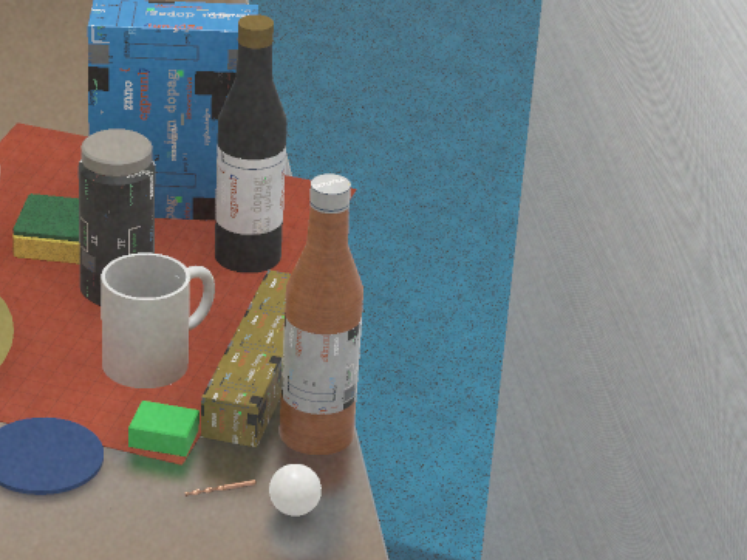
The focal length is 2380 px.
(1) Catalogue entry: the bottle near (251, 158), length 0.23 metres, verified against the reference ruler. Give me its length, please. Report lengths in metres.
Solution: 0.23 metres.
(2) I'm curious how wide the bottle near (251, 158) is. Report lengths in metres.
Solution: 0.06 metres.
